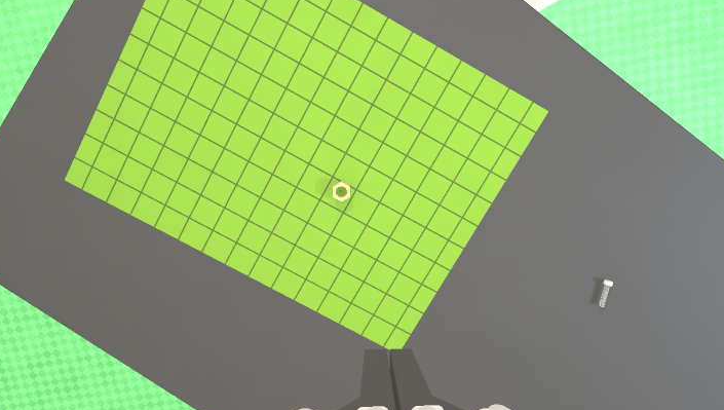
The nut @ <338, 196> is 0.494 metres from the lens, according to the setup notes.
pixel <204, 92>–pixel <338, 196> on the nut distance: 0.183 metres.
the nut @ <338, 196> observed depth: 0.494 metres.
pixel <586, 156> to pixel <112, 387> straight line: 1.625 metres.
